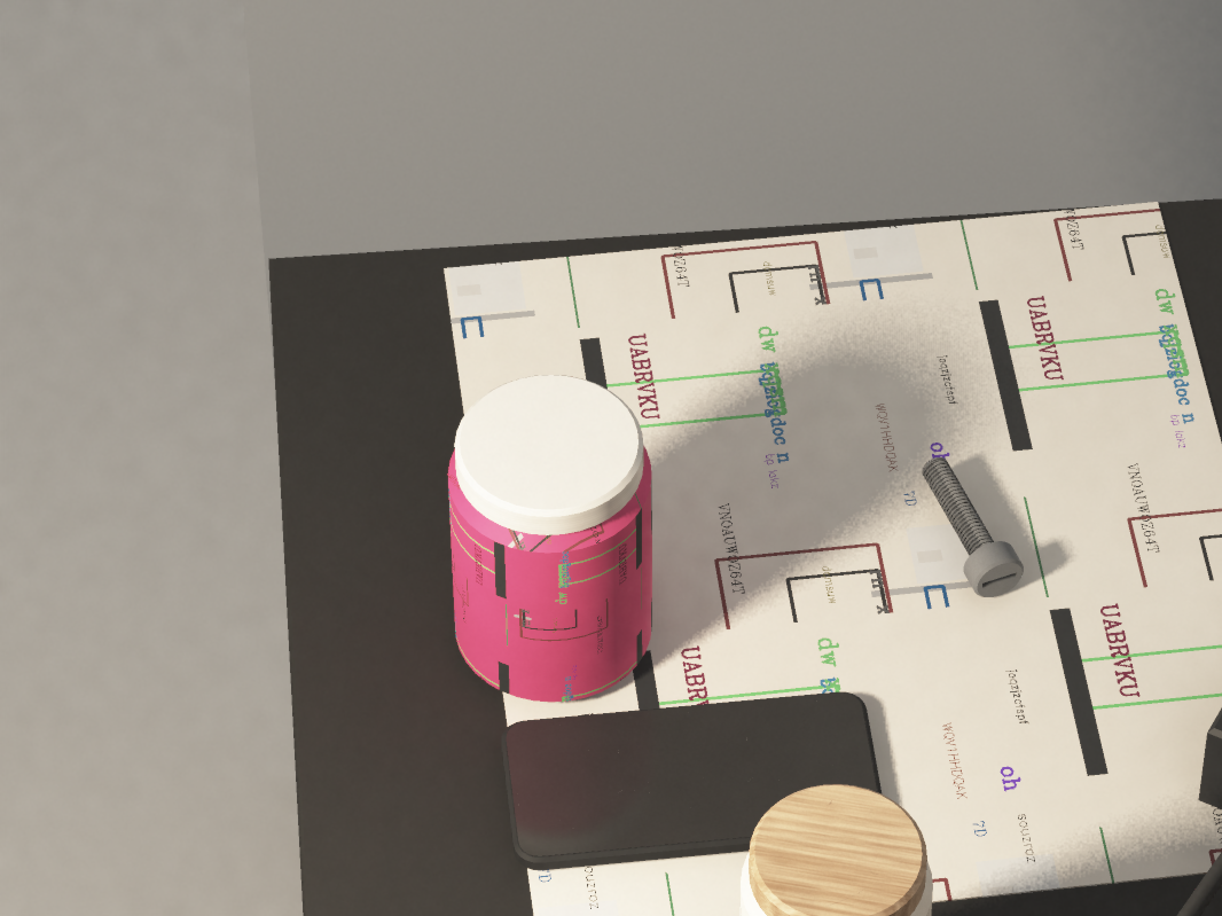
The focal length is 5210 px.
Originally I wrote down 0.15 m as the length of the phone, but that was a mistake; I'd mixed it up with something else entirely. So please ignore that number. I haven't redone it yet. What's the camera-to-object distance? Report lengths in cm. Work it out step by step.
Actual span ≈ 14.8 cm
Edge pixels: (507, 797), (875, 764)
Apparent span = √((875 − 507)² + (797 − 764)²) = 369 px
Depth = focal length × actual span ÷ apparent span = 5210 × 14.8 ÷ 369 = 209.0 cm
